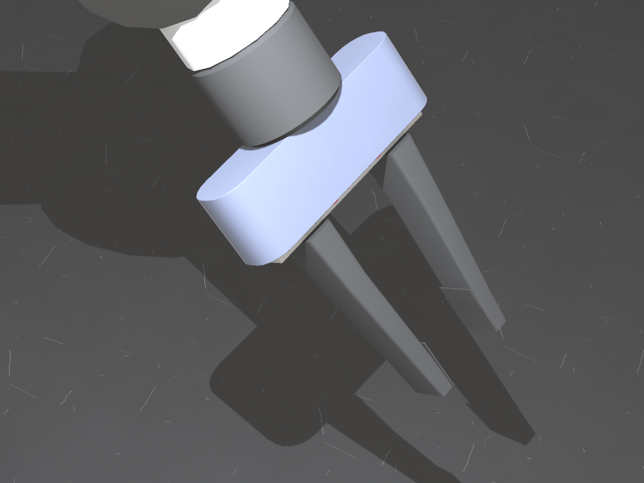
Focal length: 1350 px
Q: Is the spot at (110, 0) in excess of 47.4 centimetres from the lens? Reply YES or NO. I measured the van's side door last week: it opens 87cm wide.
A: YES
